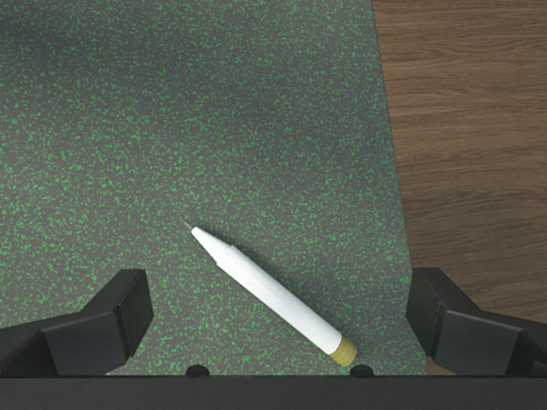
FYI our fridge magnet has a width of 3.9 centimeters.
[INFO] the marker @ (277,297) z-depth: 17.8 centimeters
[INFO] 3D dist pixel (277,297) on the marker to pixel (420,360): 10.4 centimeters
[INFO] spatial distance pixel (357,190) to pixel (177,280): 12.4 centimeters
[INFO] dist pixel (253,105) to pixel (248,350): 14.9 centimeters
